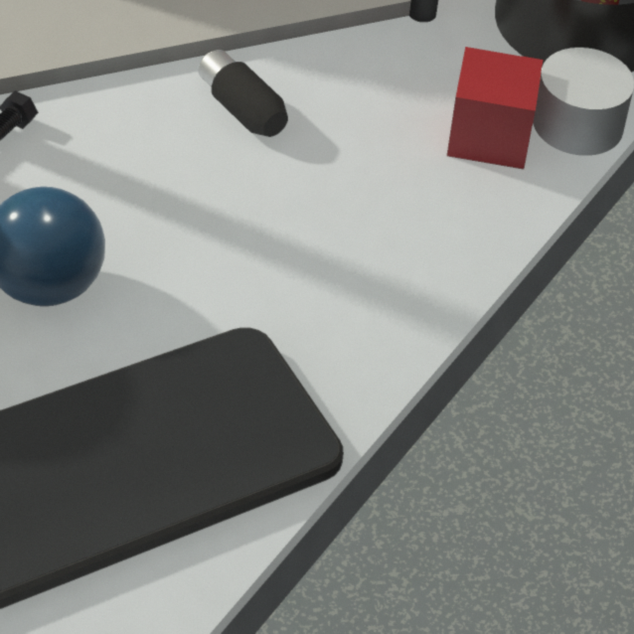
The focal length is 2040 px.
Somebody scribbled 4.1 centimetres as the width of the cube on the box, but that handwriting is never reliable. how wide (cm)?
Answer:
3.1 centimetres
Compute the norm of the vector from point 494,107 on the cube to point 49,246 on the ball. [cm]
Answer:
18.8 centimetres
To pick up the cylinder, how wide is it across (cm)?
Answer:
3.7 centimetres
